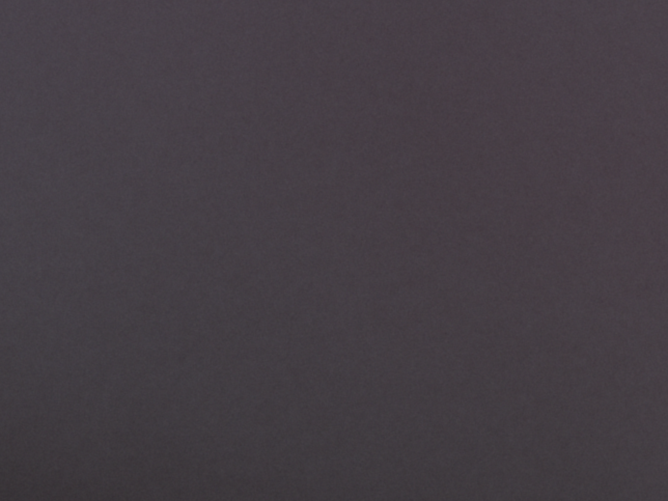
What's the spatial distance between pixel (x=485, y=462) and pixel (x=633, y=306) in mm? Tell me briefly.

Just about 37 mm.

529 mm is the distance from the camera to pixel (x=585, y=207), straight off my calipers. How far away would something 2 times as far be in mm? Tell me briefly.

Going by the figure you gave, it's 1058 mm.

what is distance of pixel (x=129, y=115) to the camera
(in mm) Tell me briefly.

It's 560 mm away.

